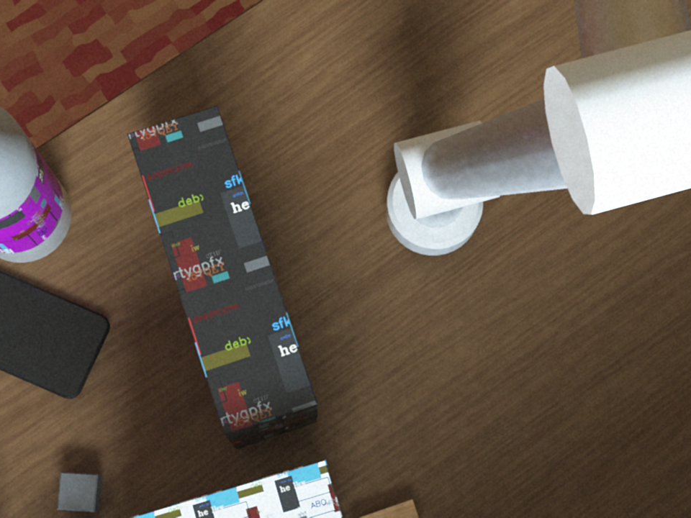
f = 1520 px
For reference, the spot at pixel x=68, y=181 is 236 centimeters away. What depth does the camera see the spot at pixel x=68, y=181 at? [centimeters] The stated value is 236 centimeters.
